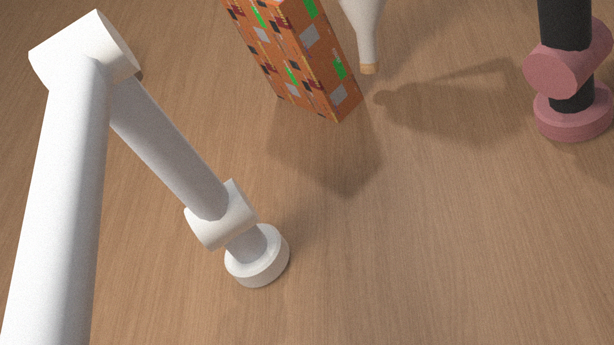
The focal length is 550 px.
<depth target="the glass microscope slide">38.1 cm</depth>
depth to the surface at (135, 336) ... 76.6 cm.
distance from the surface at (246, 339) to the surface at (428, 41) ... 56.2 cm.
